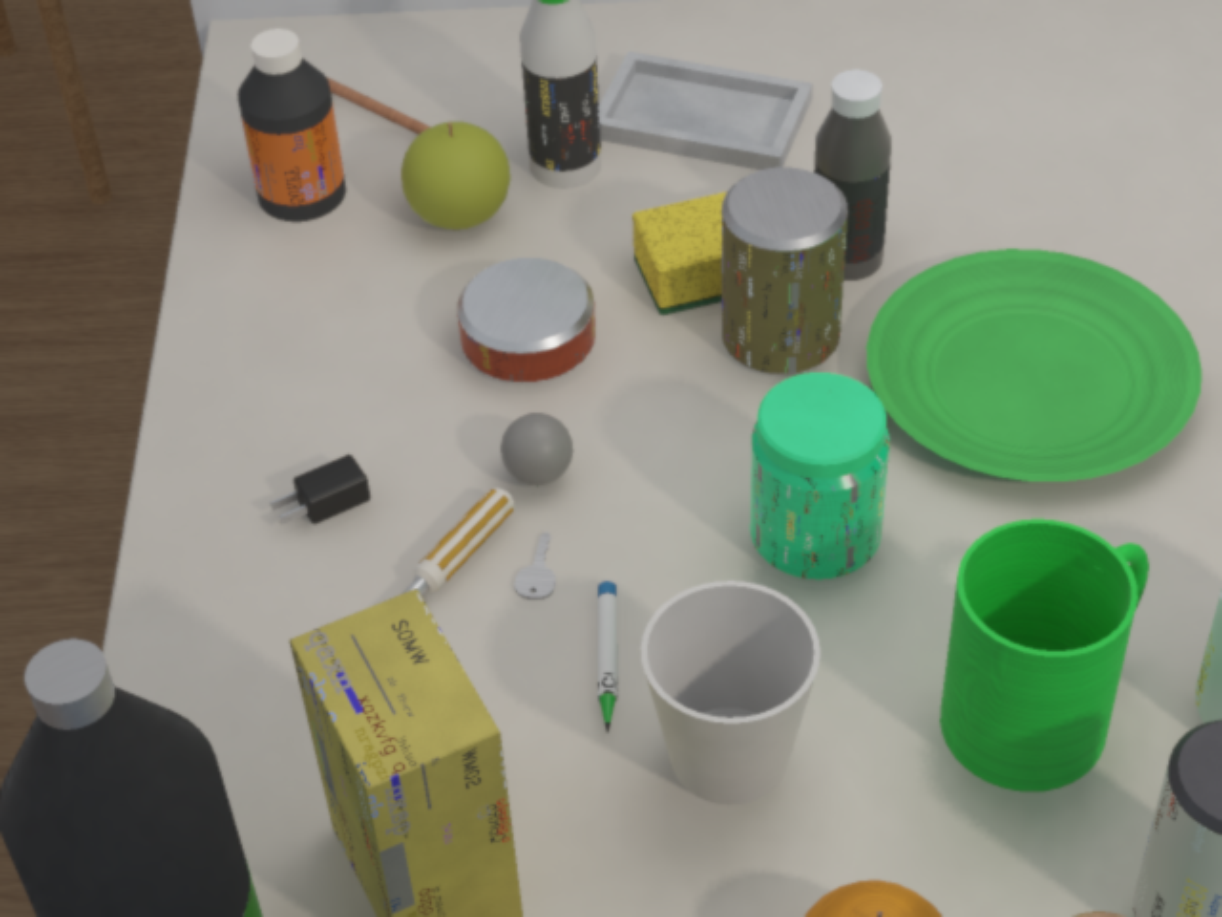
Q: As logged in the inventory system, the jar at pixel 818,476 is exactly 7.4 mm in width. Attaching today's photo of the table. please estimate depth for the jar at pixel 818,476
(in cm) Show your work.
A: 7.4 mm can't be right, so I'll go by the picture.
Physical size ≈ 7.4 cm
Endpoints: (751, 475), (886, 475)
Size in pixels = 886 - 751 = 135 px
Focal length ≈ 2170 px
Depth = focal length × physical size / size in pixels = 2170 × 7.4 / 135 = 118.9 cm
